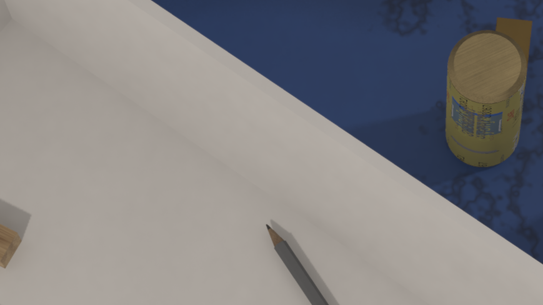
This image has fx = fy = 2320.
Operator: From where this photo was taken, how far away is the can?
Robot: 1.54m
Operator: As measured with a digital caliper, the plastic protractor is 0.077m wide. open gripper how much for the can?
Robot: 0.05m
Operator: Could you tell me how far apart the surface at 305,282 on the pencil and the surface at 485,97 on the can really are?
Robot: 0.2m
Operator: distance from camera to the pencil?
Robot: 1.63m
